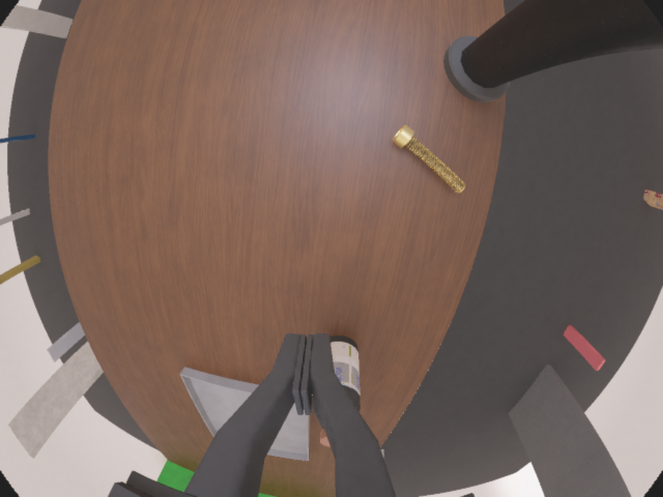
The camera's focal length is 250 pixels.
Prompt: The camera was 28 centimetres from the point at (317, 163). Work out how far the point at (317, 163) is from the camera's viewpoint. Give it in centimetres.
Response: 28

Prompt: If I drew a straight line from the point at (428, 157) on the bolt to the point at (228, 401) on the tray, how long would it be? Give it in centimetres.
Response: 58.9

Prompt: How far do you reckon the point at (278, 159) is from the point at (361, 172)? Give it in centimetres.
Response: 10

